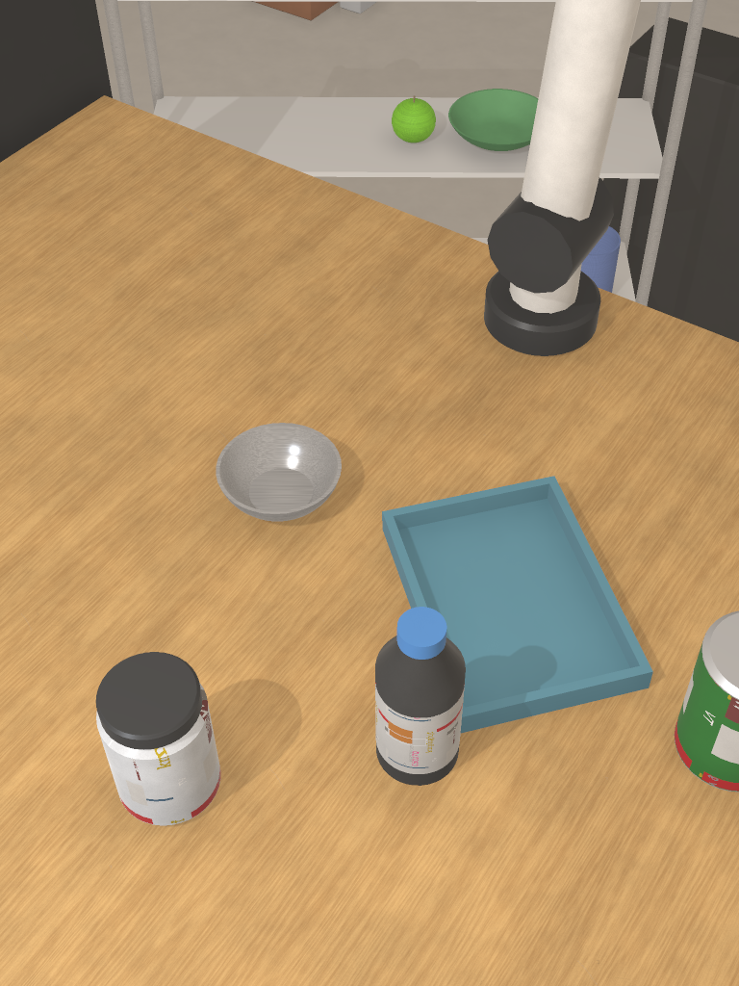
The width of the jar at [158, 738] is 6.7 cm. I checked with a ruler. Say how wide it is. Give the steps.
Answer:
Real span ≈ 6.7 cm (your figure)
There's nothing to calculate: the width is 6.7 cm.
